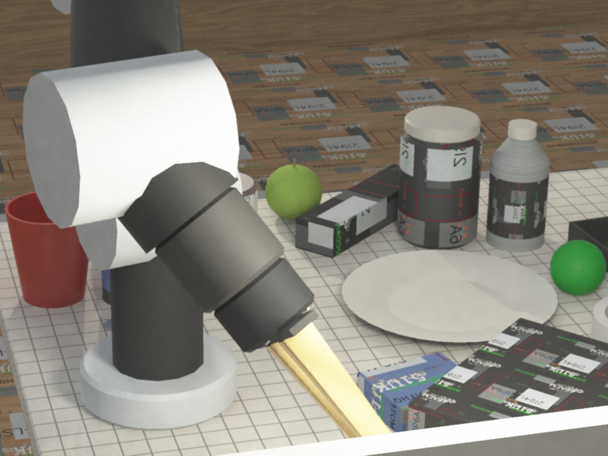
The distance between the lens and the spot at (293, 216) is 6.4 feet.
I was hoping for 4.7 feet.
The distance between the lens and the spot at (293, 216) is 6.4 feet.
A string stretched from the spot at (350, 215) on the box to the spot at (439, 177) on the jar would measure 0.3 feet.
